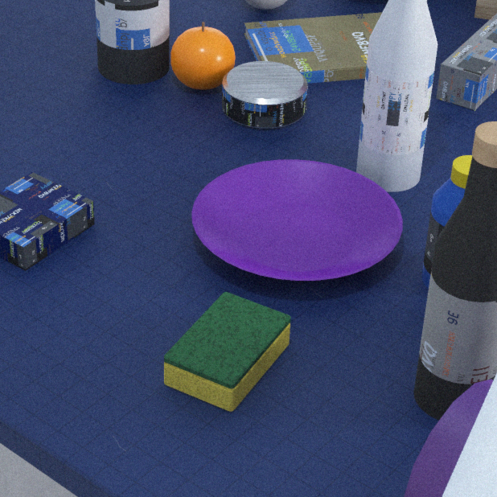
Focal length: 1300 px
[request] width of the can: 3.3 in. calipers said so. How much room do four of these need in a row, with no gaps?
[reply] 13.2 in.
